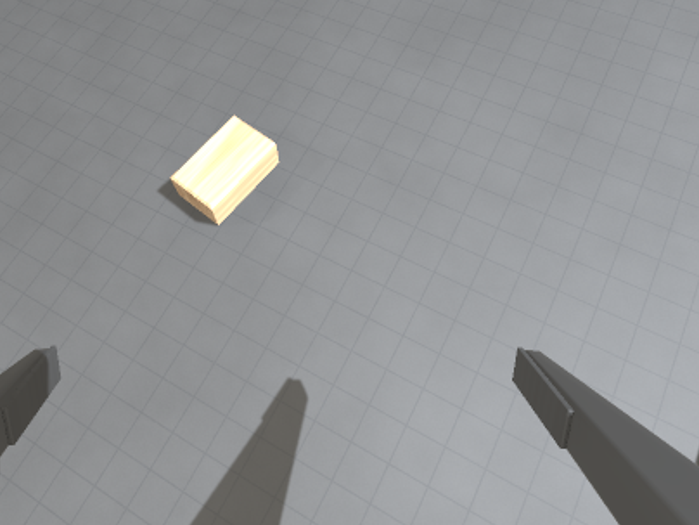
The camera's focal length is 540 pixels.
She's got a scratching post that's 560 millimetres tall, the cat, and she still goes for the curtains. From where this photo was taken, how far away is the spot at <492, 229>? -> 250 millimetres
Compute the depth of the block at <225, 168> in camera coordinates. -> 239 millimetres
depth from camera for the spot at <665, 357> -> 231 millimetres
